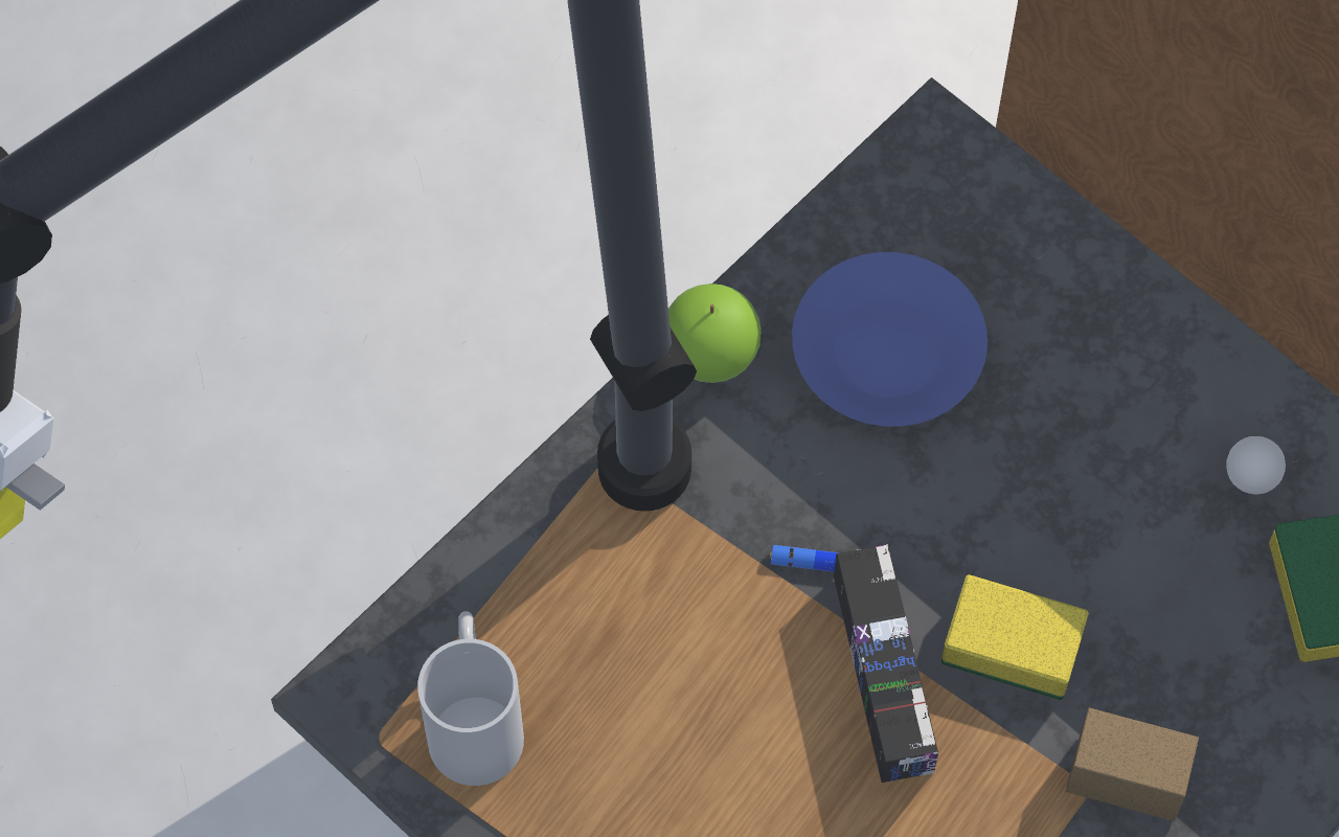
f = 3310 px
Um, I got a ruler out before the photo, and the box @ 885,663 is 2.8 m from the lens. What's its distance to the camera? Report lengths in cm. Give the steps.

Distance ≈ 280.0 cm (as stated)
No estimate is needed, so the answer is 280.0 cm.
